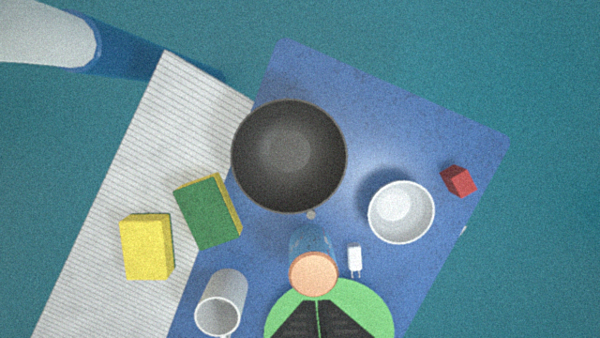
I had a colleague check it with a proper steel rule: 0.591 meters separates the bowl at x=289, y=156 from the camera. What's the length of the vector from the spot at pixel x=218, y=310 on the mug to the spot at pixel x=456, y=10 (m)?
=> 1.578 meters
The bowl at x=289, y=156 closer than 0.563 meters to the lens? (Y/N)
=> N
